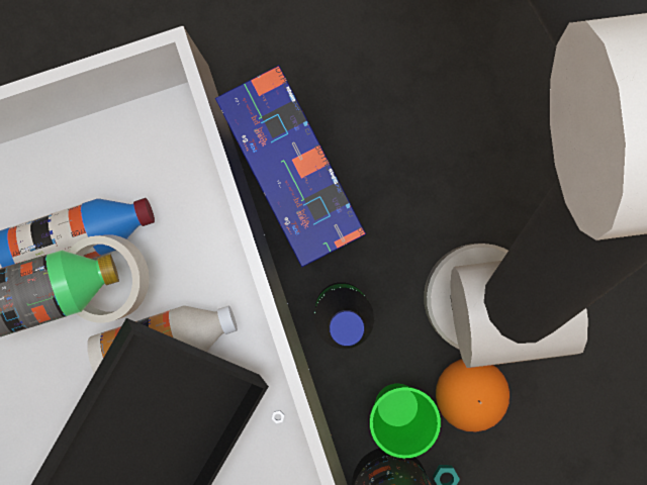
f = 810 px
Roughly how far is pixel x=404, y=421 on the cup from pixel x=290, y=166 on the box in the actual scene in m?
approx. 0.377 m

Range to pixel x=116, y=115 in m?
approx. 0.94 m

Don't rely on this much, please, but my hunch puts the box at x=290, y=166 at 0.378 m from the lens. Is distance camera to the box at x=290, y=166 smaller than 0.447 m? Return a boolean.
false

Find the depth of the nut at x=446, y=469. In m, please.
approx. 0.929 m

